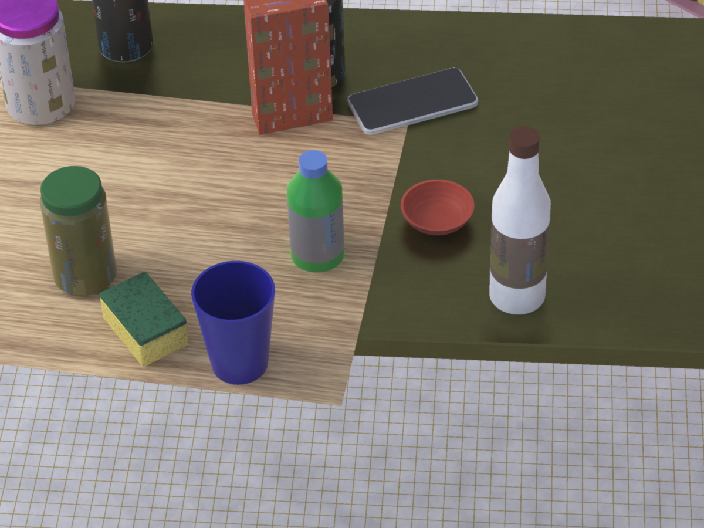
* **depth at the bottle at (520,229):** 7.3 ft
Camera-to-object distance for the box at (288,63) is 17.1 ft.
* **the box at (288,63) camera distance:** 17.1 ft
